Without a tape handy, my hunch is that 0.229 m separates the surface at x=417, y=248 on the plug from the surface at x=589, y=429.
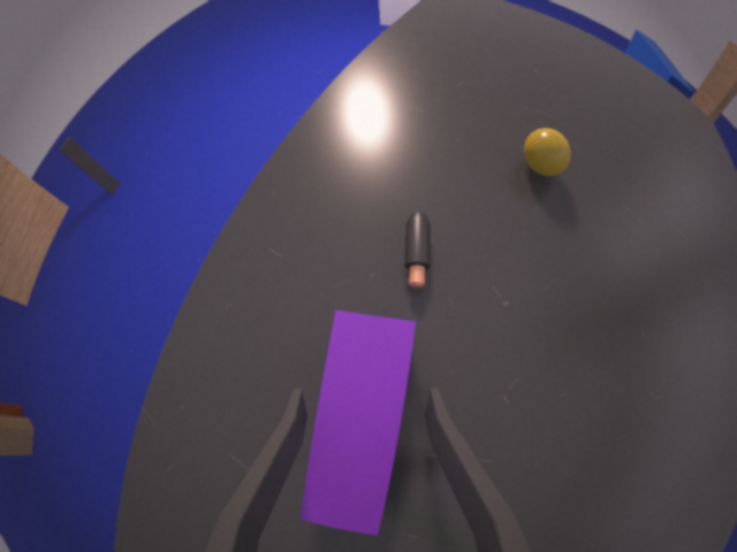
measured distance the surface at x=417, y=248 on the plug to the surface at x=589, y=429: 0.188 m
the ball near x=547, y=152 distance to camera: 0.187 m
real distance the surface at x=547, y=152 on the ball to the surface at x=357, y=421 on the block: 0.234 m
